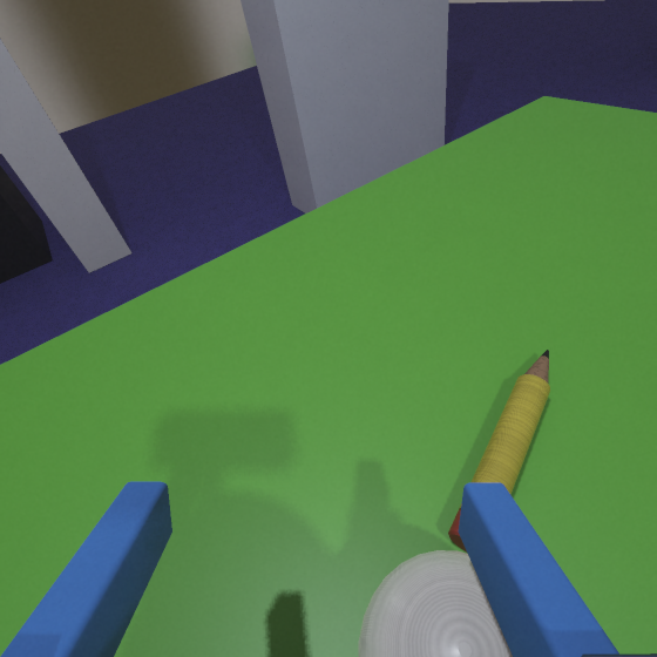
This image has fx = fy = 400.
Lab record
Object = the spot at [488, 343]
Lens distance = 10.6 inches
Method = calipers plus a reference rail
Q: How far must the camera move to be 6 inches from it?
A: 4.6 inches
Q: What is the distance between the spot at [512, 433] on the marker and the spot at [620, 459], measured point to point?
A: about 2.2 inches
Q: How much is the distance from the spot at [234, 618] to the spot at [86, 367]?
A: about 9 inches
